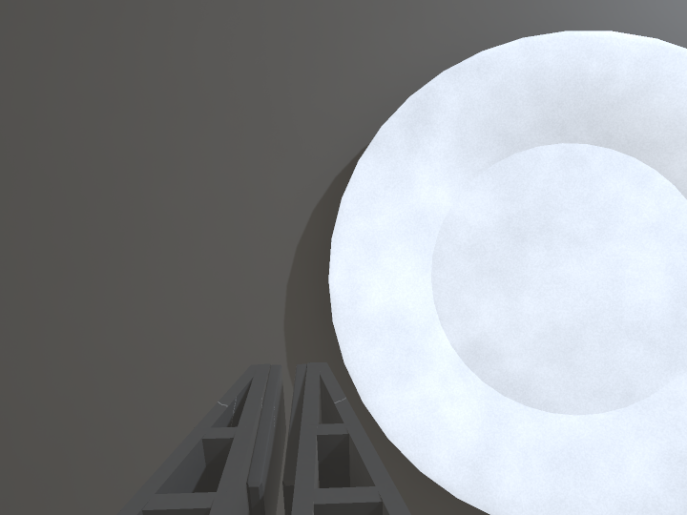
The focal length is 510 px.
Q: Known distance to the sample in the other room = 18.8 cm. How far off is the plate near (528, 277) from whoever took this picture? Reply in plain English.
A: Looks like 23.1 cm.
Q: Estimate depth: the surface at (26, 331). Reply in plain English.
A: About 26.3 cm from the camera.
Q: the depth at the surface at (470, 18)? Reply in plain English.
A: 24.8 cm from the camera.
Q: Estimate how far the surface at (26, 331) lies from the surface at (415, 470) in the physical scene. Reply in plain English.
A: approx 20.6 cm
